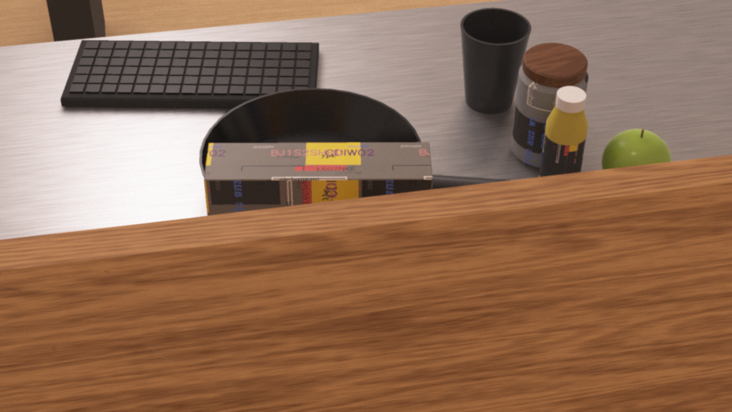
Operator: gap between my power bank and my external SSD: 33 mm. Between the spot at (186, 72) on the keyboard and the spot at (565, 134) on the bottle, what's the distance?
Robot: 479 mm.
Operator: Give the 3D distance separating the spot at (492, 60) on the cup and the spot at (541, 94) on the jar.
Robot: 107 mm.
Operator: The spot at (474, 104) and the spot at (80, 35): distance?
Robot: 1663 mm.
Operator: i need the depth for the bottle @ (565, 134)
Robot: 1205 mm.
